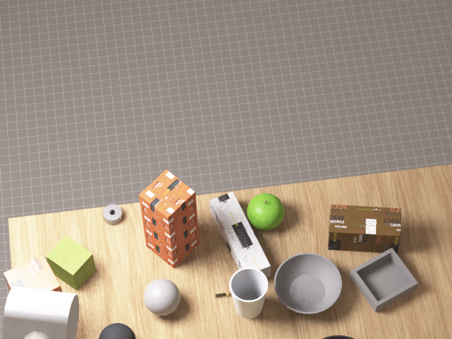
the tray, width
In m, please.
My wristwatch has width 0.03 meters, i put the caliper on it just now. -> 0.1 meters
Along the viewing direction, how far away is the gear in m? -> 2.61 meters
